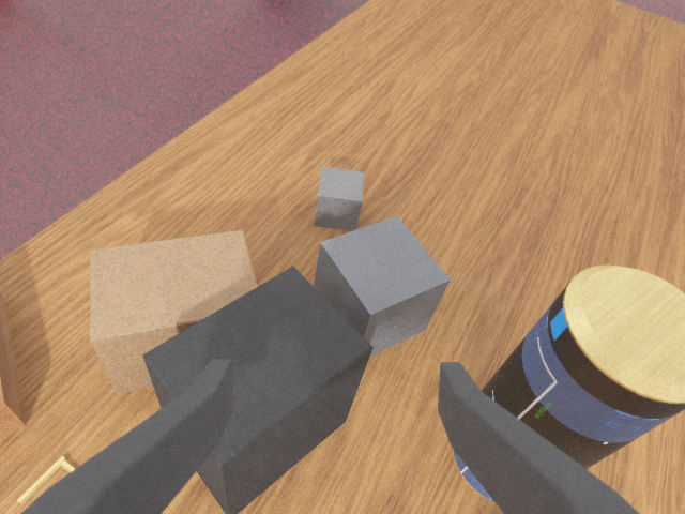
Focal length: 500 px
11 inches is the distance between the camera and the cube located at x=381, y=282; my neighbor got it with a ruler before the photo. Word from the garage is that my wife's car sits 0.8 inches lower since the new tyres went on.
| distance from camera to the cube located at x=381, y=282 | 11 inches |
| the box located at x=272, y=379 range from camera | 8 inches |
